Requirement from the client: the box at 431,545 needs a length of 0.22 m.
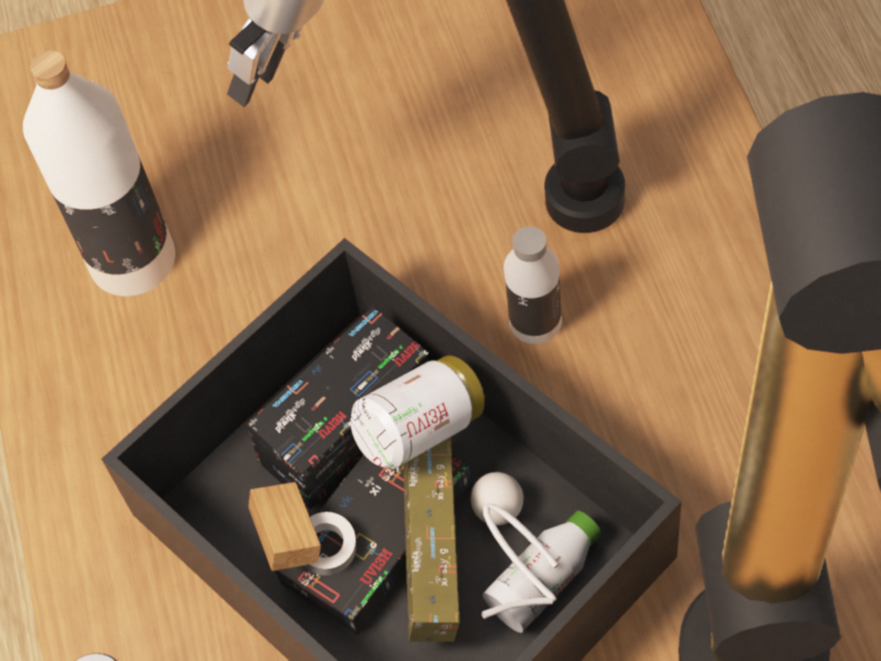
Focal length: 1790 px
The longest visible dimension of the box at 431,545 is 0.17 m.
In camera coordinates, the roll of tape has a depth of 1.56 m.
